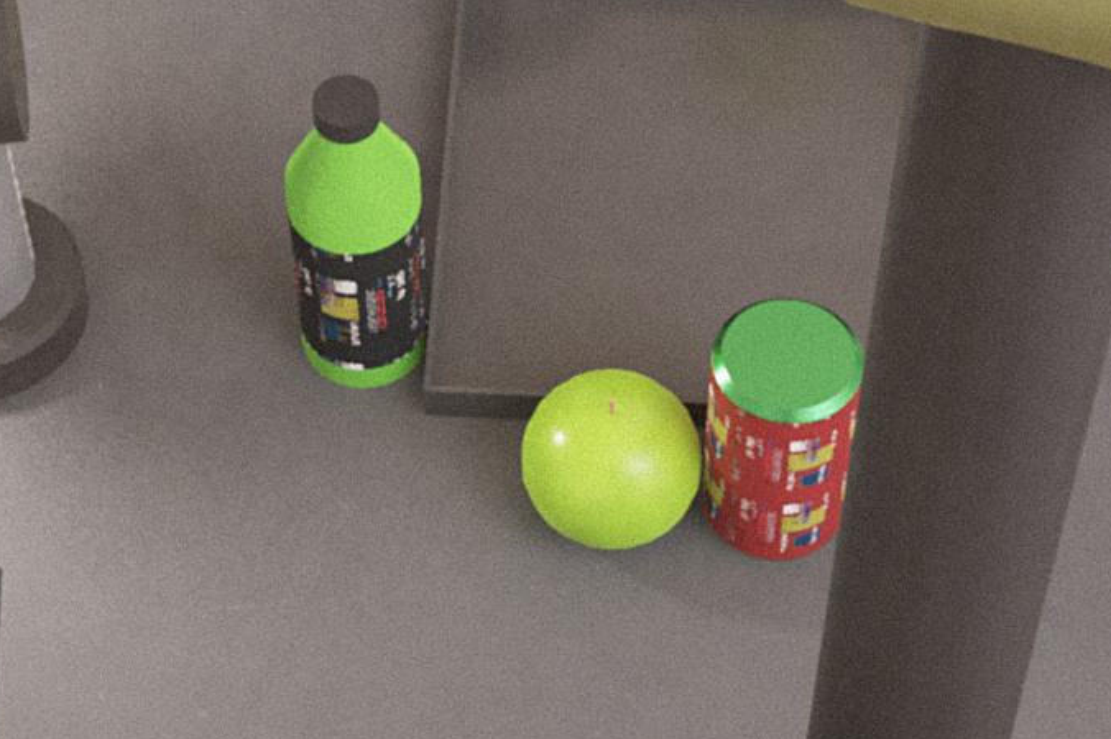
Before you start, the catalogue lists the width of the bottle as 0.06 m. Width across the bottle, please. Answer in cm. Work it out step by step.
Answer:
True size ~ 6.0 cm (given)
So the width is 6.0 cm.
